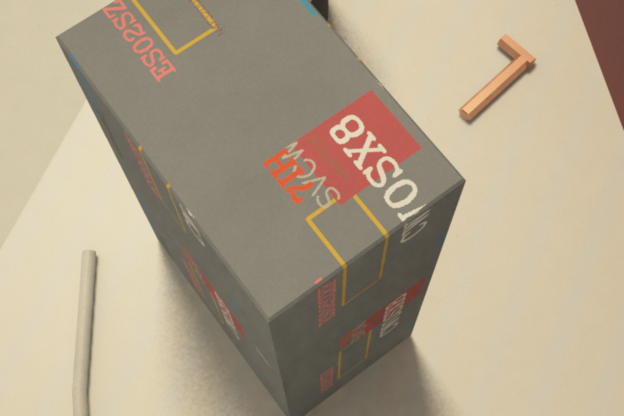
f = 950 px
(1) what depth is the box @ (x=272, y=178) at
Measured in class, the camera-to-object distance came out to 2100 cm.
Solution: I think there's been a mix-up: it looks like 24.7 cm, not 2100 cm.
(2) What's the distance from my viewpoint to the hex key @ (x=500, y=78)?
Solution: 44.5 cm
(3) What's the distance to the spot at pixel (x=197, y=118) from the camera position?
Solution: 25.4 cm
